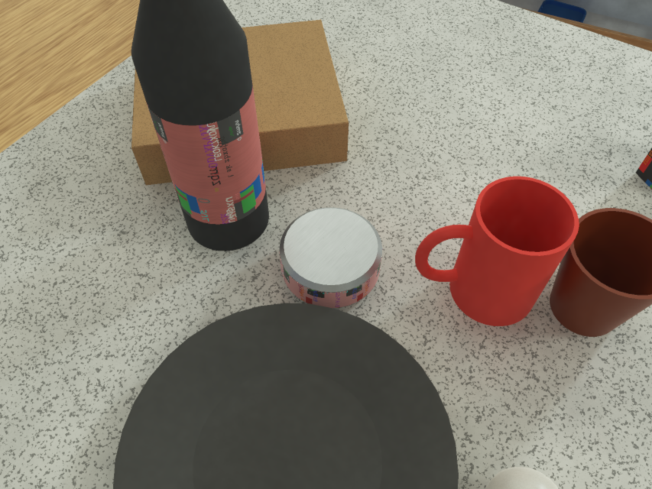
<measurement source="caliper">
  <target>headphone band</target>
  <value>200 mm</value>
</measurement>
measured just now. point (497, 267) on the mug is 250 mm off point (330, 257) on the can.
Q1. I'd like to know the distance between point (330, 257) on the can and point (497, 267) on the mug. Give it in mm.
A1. 250

